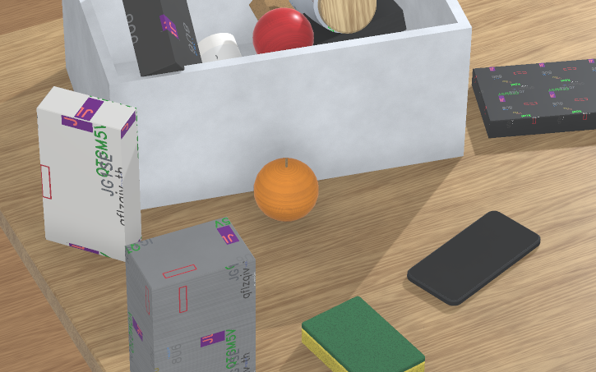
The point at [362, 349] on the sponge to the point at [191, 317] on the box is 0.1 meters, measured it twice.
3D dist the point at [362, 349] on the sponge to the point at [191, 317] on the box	0.1 meters.
